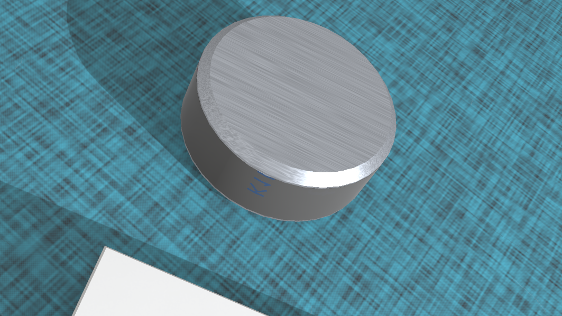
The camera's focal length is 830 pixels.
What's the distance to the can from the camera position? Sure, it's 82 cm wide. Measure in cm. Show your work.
82 cm can't be right, so I'll go by the picture.
Actual size ≈ 8.2 cm
Opposite edges: (191, 79), (384, 160)
Size in pixels = √((384 − 191)² + (160 − 79)²) = 209 px
Distance from the camera = focal length × actual size ÷ size in pixels = 830 × 8.2 ÷ 209 = 32.6 cm
